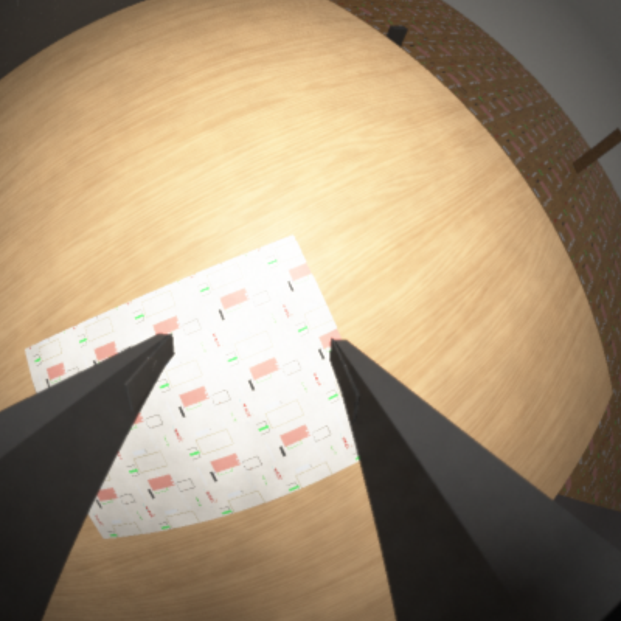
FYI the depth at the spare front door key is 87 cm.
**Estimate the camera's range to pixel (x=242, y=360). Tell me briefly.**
Measured from the camera, pixel (x=242, y=360) is 23.5 cm away.

